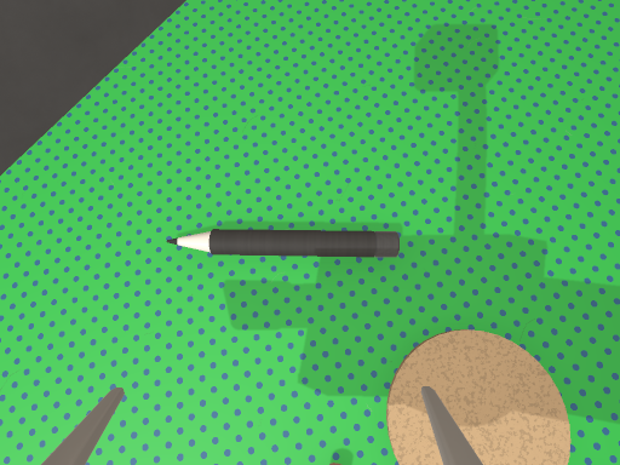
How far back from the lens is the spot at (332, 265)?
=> 195 millimeters
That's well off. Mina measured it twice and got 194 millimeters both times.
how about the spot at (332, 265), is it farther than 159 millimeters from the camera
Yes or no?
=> Yes
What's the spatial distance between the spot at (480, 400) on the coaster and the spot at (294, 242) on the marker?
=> 124 millimeters
